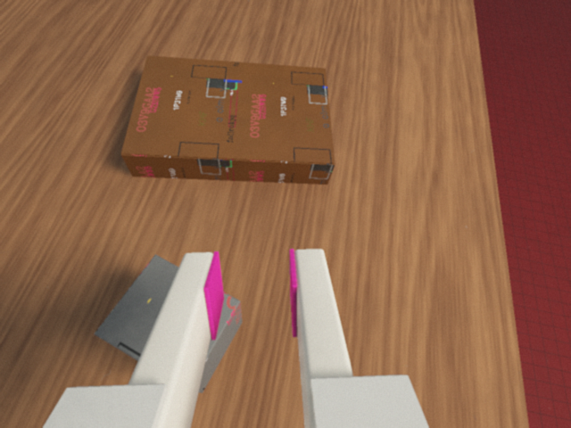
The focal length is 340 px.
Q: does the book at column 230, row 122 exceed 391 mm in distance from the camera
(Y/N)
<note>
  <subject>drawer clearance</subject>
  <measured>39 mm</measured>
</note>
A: N
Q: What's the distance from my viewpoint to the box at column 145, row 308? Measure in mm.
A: 210 mm
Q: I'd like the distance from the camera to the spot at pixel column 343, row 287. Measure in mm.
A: 302 mm
